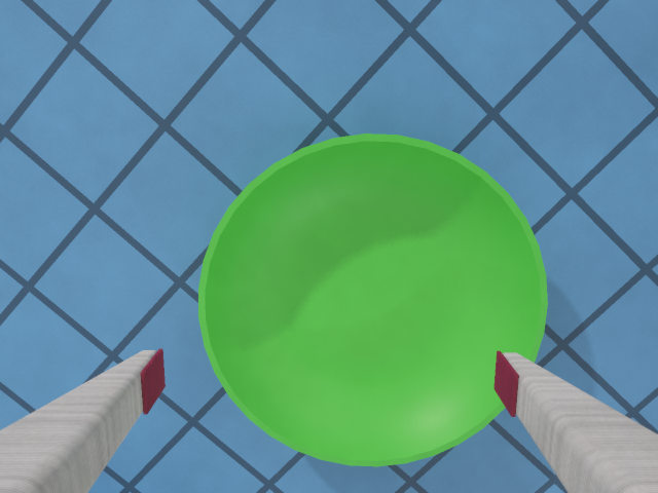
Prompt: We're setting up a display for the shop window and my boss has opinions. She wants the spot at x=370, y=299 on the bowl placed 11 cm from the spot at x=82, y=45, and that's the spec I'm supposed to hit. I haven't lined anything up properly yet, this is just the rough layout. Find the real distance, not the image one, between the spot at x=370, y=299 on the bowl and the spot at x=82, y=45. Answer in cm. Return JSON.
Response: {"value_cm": 18}

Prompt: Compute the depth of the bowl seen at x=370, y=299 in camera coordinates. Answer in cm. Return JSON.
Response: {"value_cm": 26}

